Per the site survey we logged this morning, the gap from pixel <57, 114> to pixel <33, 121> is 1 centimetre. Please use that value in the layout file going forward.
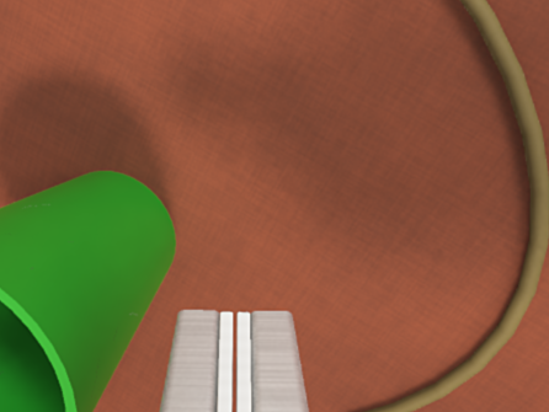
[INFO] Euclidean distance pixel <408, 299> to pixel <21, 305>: 12 centimetres
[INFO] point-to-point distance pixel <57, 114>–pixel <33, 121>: 1 centimetre
